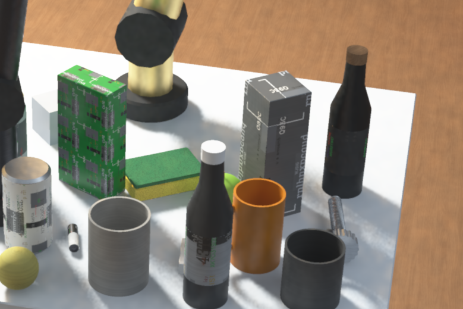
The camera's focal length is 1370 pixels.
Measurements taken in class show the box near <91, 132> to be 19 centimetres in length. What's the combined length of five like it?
95 centimetres

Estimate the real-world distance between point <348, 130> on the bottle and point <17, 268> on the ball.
about 53 centimetres

